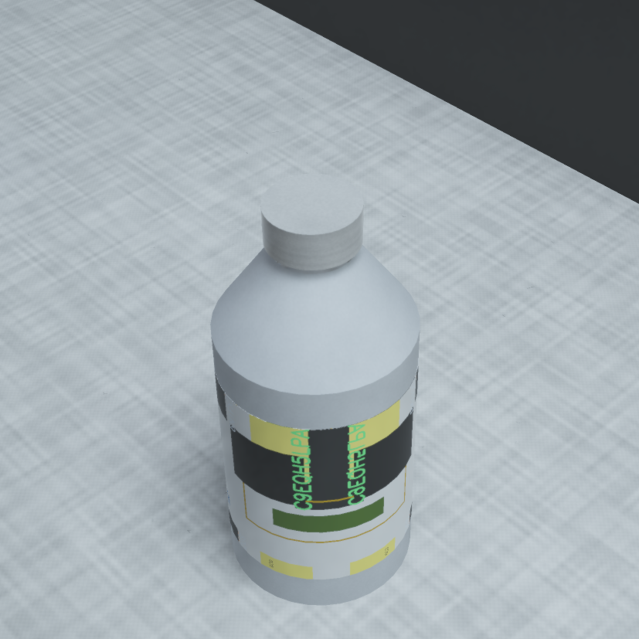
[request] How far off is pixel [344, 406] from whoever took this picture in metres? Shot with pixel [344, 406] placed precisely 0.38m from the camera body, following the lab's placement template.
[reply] 0.38
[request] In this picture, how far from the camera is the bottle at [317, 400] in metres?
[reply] 0.377
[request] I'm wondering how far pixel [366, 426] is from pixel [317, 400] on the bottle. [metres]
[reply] 0.022
